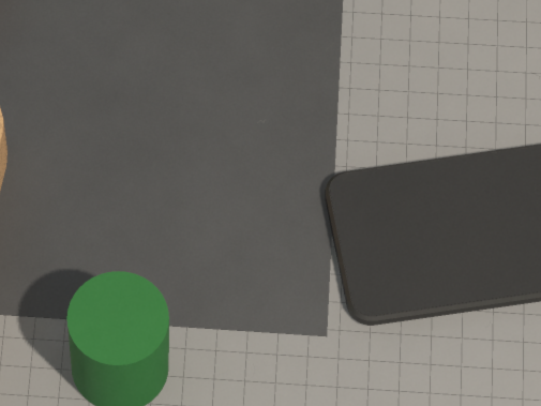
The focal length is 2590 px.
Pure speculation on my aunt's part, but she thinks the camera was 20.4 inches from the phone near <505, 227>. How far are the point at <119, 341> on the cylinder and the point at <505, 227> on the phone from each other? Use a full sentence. Measured point to point, the point at <119, 341> on the cylinder and the point at <505, 227> on the phone are 7.6 inches apart.
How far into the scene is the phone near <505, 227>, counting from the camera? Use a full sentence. The z-distance from the camera to the phone near <505, 227> is 45.9 inches.
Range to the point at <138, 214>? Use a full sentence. Measured from the camera, the point at <138, 214> is 46.1 inches away.
